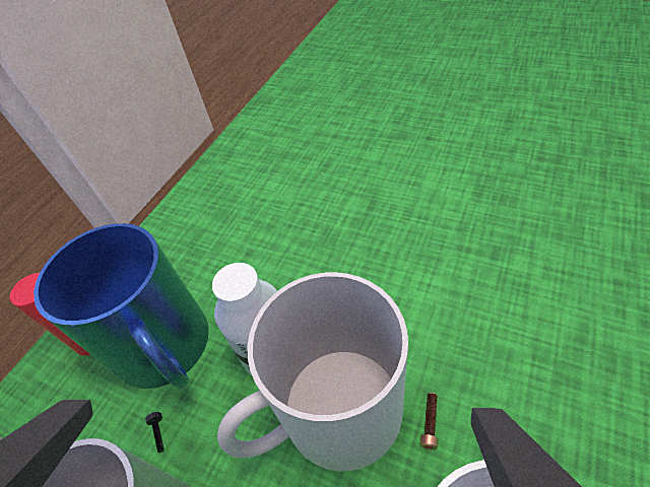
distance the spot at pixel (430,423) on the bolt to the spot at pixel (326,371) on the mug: 8.7 centimeters.
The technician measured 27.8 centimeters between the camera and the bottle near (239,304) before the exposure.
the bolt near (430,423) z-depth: 30.6 centimeters.
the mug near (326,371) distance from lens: 34.5 centimeters.
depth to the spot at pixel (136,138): 162.4 centimeters.
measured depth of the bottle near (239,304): 27.8 centimeters.
